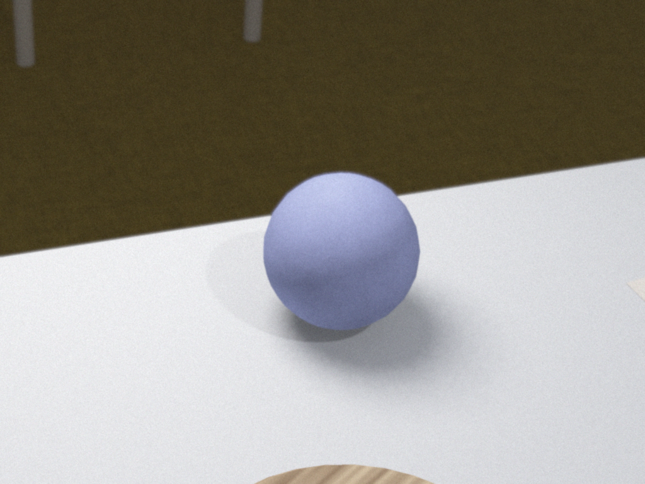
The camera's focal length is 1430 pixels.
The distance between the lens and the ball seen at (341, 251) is 49 cm.
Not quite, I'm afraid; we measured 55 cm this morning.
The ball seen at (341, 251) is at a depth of 55 cm.
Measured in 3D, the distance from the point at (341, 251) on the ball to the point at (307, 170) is 183.4 cm.
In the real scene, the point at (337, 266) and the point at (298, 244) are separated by 1.8 cm, point to point.
